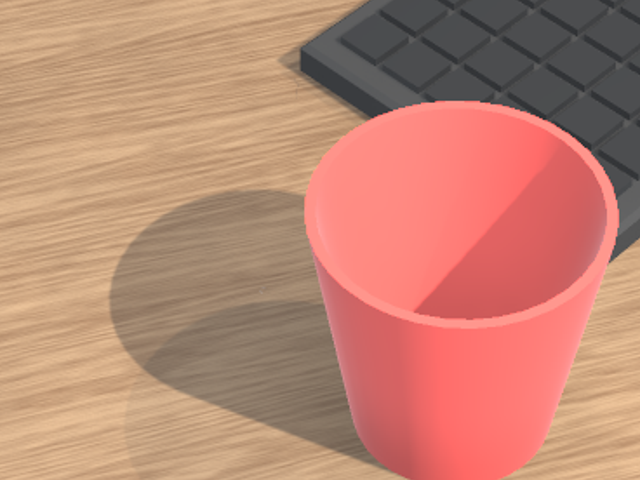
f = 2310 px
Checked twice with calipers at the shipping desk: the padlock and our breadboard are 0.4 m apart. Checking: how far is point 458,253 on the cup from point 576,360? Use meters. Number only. 0.051
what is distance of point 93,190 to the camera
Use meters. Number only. 0.738
